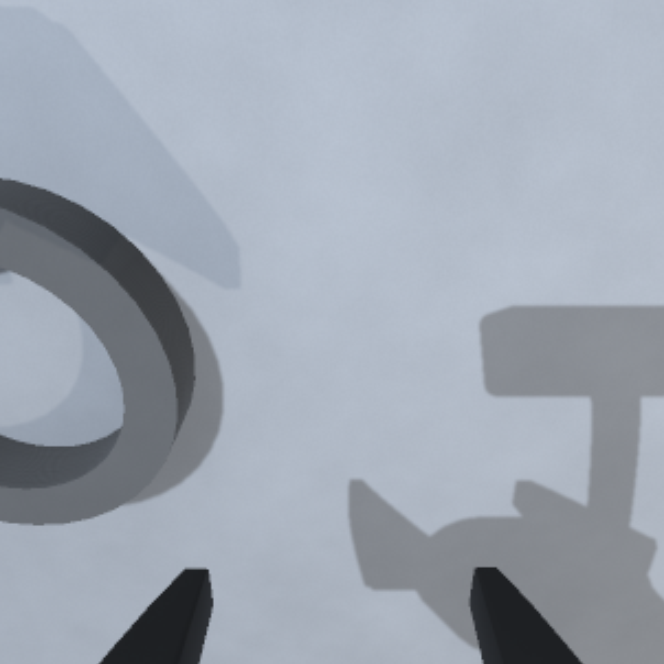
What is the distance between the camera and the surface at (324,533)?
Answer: That's 22.8 cm.
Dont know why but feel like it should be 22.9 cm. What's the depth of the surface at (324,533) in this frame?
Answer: Roughly 22.8 cm from the viewpoint.
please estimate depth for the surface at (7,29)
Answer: Roughly 16.4 cm.
